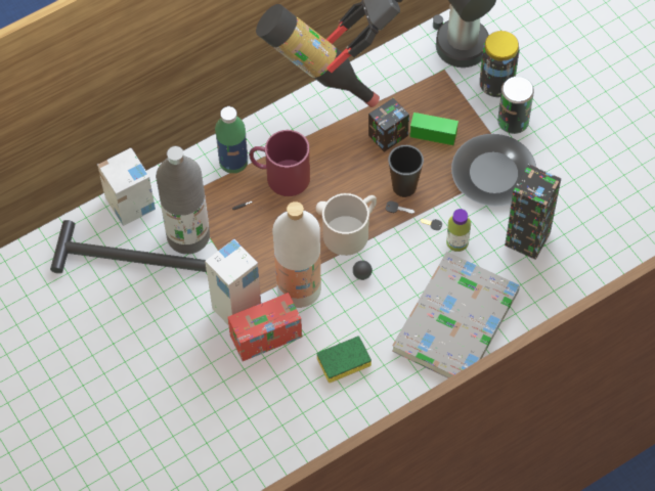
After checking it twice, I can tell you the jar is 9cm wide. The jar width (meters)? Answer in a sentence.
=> I'll go with the given 0.09 metres.
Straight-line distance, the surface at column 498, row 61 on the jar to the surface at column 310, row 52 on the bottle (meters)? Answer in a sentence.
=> It comes to 0.48 metres.
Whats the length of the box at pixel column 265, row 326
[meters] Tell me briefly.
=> 0.16 metres.
